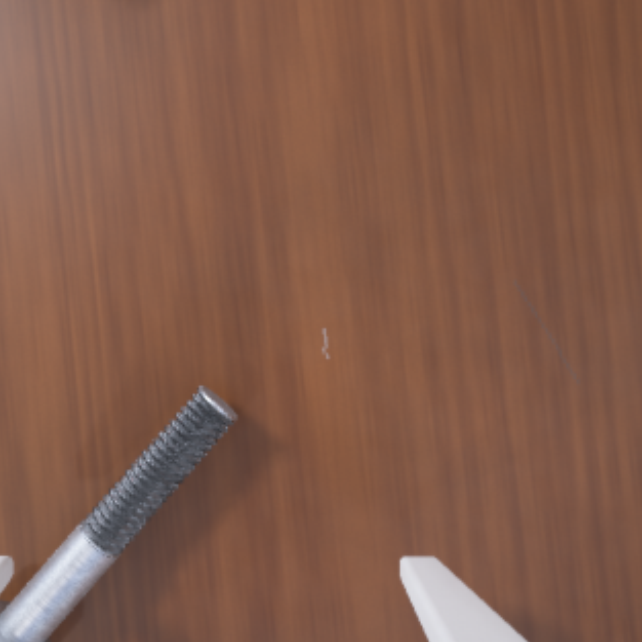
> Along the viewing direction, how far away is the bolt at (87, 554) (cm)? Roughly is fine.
16cm.
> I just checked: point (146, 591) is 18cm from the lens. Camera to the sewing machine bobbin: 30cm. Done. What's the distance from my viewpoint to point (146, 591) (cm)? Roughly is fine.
18cm.
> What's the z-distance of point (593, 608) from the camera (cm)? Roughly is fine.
19cm.
